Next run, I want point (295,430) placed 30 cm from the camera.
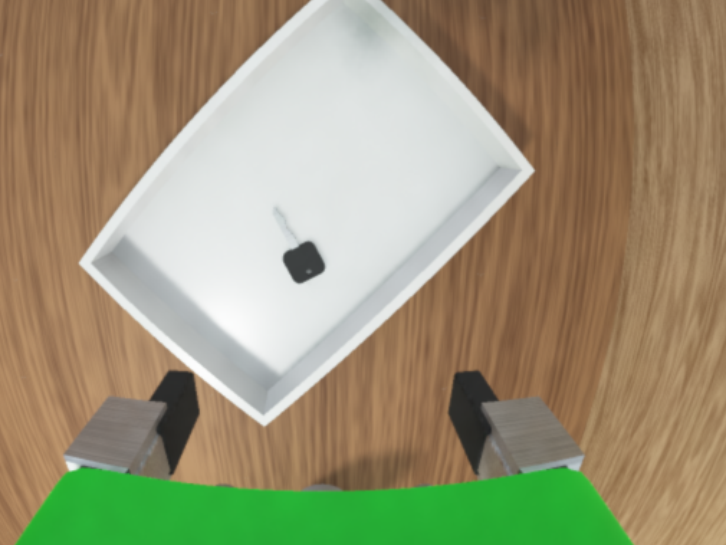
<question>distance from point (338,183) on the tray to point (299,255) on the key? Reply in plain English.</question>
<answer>Looks like 6 cm.</answer>
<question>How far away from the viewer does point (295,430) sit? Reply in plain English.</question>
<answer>Roughly 34 cm from the viewpoint.</answer>
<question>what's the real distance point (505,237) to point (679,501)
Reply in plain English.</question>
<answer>approx 27 cm</answer>
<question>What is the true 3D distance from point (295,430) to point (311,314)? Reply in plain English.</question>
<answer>Estimated: 11 cm.</answer>
